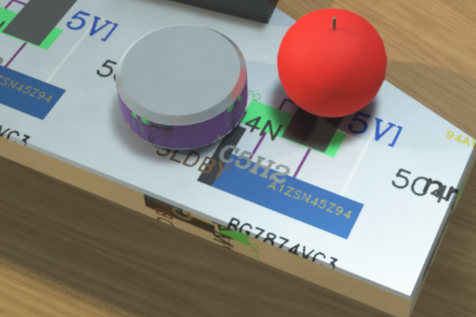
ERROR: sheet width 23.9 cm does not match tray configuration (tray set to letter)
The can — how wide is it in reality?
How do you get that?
Depth ≈ 68.3 cm
Endpoints: (117, 93), (246, 80)
Size in the image = √((246 − 117)² + (93 − 80)²) = 130 px
Focal length ≈ 1060 px
True size = depth × size in the image / focal length = 68.3 × 130 / 1060 = 8.4 cm
